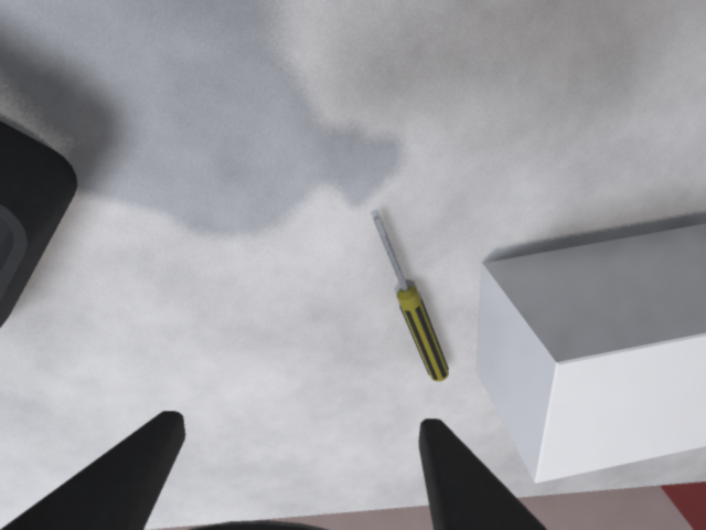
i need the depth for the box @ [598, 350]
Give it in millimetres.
183 mm.
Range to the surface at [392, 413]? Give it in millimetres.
293 mm.
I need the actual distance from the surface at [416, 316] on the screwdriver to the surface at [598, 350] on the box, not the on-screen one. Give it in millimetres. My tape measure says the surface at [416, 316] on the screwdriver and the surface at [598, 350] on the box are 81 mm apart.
81 mm.
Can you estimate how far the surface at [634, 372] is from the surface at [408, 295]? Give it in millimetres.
96 mm.
